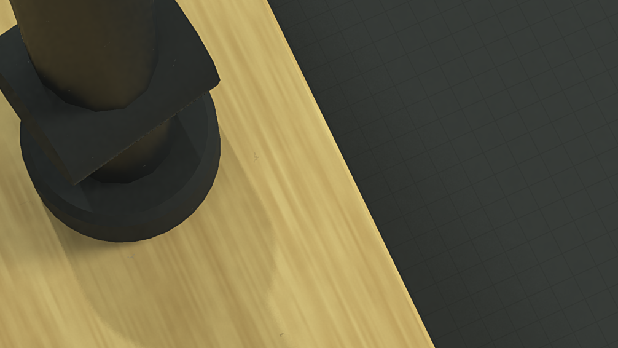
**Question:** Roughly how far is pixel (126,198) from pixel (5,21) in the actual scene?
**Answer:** roughly 11.6 cm

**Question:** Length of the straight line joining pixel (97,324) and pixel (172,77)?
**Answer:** roughly 15.7 cm

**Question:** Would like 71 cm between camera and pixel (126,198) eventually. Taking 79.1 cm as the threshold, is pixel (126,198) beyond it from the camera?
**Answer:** yes

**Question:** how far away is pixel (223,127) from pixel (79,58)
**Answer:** roughly 21.9 cm

